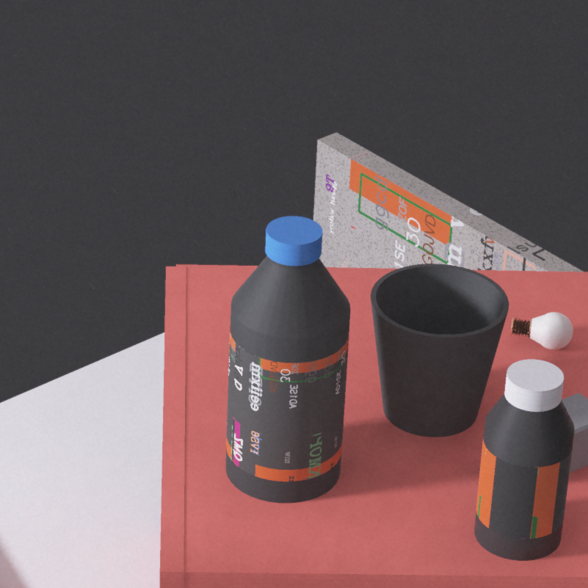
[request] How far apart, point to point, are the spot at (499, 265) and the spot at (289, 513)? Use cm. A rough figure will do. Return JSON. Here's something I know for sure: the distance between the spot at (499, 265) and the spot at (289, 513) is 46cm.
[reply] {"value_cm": 46}
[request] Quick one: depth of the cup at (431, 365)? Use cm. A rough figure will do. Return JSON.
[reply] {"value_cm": 127}
